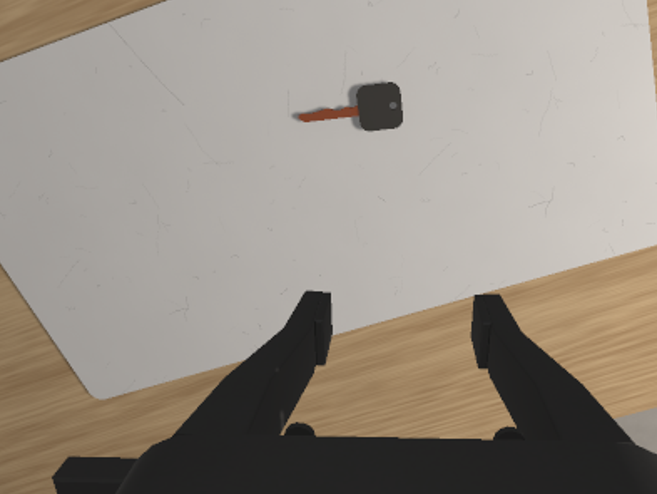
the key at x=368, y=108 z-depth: 30cm
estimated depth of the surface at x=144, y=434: 41cm
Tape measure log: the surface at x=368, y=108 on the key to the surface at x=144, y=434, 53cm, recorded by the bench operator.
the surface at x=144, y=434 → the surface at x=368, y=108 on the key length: 53cm
